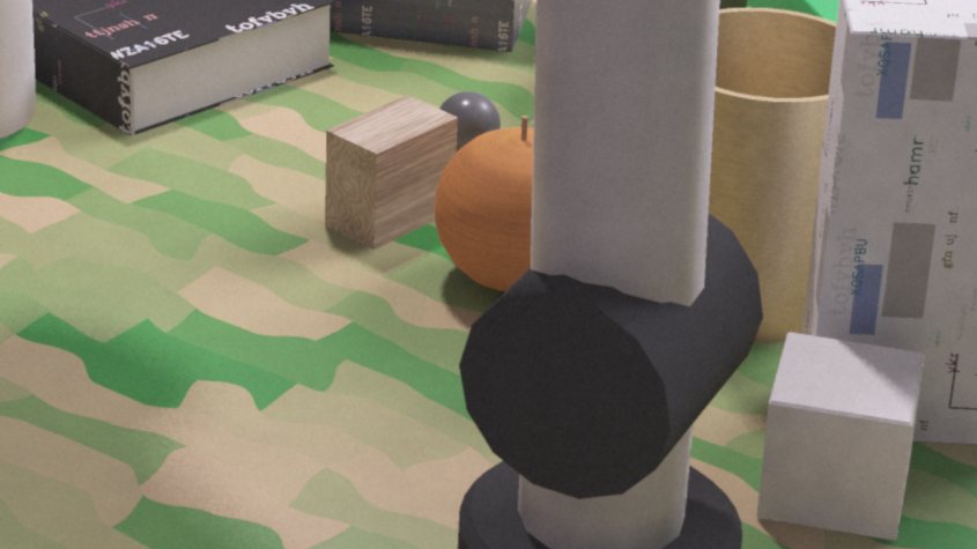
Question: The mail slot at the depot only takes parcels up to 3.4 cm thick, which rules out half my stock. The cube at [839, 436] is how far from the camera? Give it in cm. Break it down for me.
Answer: Real size ≈ 5.1 cm
Endpoints: (766, 424), (910, 447)
Size in the image = √((910 - 766)² + (447 - 424)²) = 146 px
Focal length ≈ 2700 px
Distance from the camera = focal length · real size / size in the image = 2700 · 5.1 / 146 = 94.3 cm
